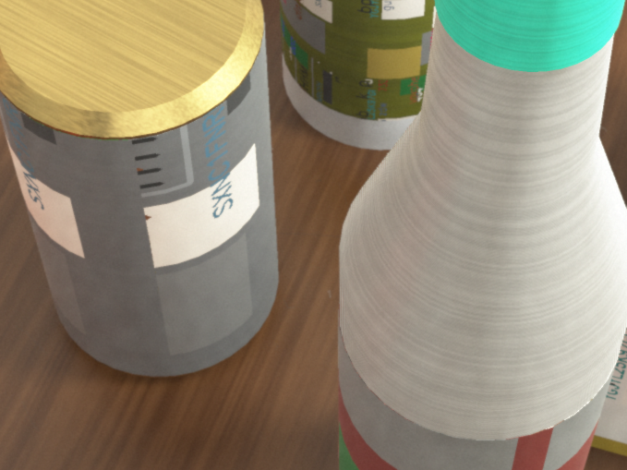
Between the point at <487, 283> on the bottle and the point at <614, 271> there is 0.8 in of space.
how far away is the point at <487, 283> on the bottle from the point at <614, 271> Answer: 0.8 in
